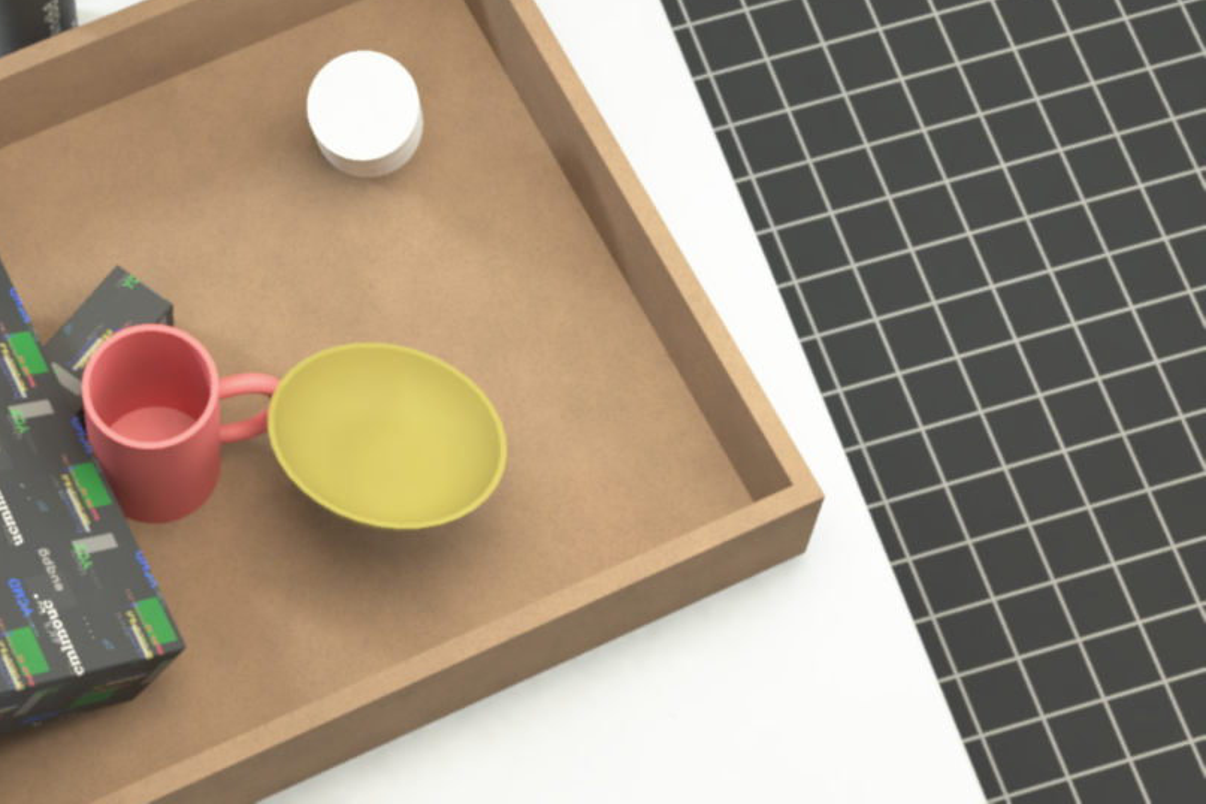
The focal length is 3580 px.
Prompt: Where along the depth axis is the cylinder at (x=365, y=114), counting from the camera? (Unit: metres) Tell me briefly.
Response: Approximately 1.84 meters.

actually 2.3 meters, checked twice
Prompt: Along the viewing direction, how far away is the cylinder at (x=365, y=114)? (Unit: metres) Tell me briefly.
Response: That's given as 2.3 meters.

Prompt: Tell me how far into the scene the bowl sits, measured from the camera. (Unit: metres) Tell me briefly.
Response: The camera is 2.25 meters from the bowl.

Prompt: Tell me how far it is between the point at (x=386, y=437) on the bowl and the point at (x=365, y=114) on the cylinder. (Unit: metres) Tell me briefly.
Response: 0.21 meters

